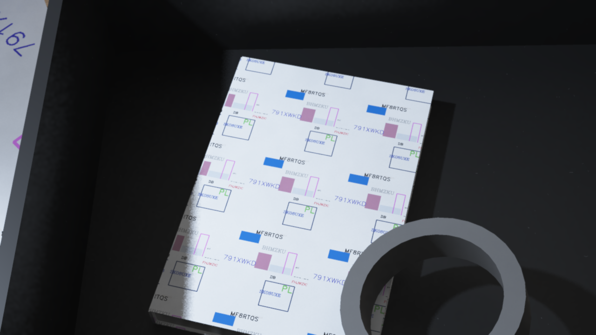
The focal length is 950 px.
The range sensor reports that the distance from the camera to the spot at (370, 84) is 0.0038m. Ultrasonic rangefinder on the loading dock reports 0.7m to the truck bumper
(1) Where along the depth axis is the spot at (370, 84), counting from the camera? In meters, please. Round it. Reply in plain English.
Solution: Roughly 0.62m. The 0.0038m figure must have the wrong number or unit.
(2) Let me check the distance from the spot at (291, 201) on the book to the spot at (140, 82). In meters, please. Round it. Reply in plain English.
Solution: I'd say 0.15m.
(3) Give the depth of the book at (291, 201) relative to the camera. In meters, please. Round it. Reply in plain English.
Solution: Its depth is about 0.57m.
